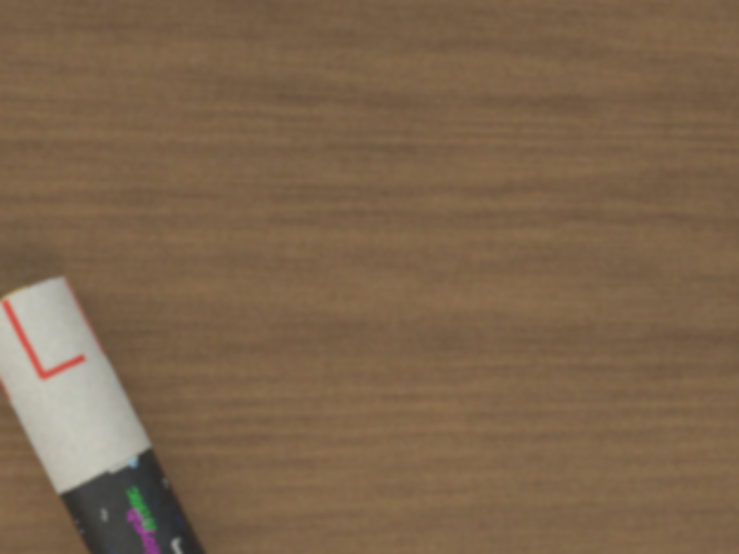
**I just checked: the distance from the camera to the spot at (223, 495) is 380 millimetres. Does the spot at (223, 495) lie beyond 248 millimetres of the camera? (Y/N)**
Y

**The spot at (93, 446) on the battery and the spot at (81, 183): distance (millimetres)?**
82

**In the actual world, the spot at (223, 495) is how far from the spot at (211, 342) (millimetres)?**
46

